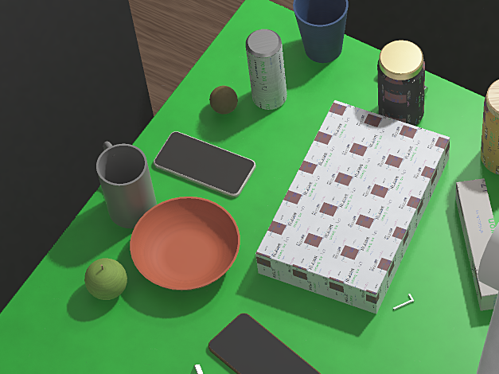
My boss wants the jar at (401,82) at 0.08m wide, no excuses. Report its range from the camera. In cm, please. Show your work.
Actual size ~ 6.7 cm
Opposite edges: (378, 83), (424, 83)
Apparent size = 424 - 378 = 46 px
Focal length ~ 1680 px
Depth = focal length * actual size / apparent size = 1680 * 6.7 / 46 = 244.7 cm
